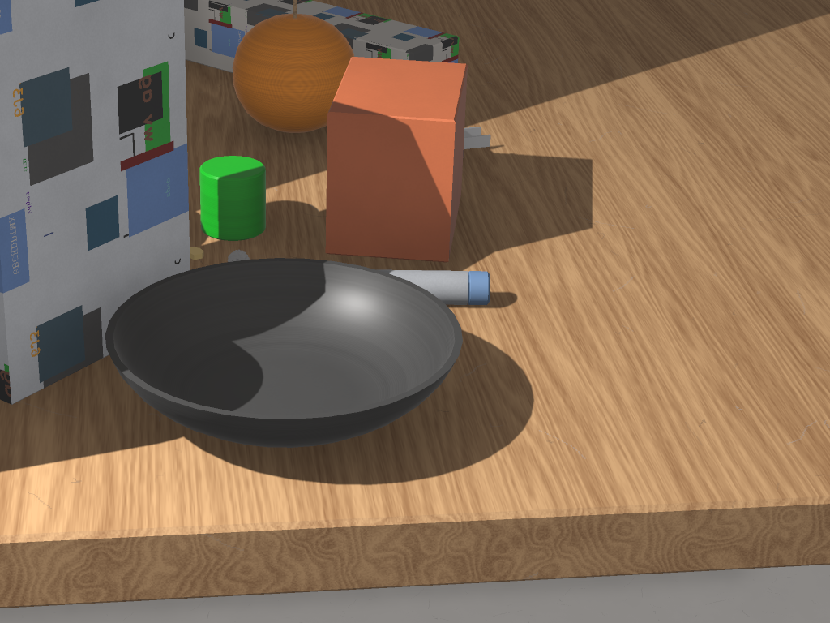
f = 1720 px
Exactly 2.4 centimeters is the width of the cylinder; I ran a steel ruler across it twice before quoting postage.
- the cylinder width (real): 2.4 centimeters
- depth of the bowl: 55.8 centimeters
